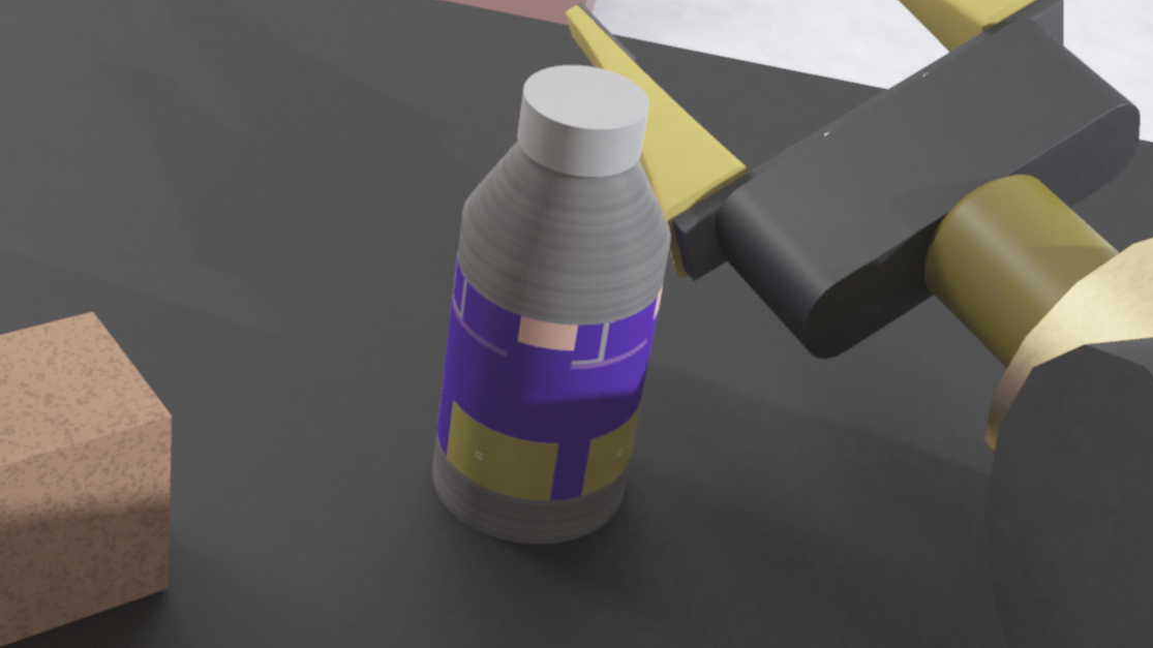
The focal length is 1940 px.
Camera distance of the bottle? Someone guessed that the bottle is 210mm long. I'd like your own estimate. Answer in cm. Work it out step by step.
Real size ≈ 12.6 cm
Opposite edges: (525, 543), (586, 66)
Apparent size = sqrt((586 - 525)^2 + (543 - 66)^2) = 481 px
Distance = focal length * real size / apparent size = 1940 * 12.6 / 481 = 50.8 cm
